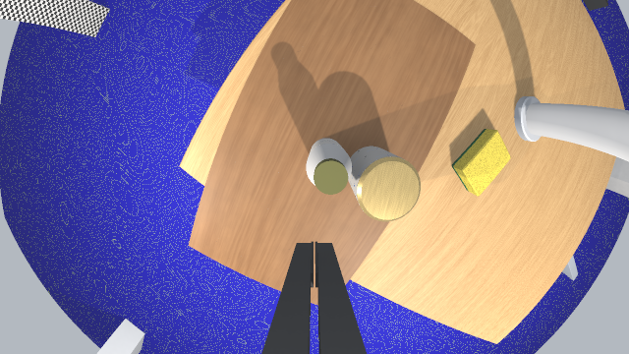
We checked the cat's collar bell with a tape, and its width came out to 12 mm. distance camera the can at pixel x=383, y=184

Maybe 233 mm.

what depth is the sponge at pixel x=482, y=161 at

About 297 mm.

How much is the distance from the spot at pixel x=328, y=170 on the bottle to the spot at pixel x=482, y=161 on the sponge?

Just about 275 mm.

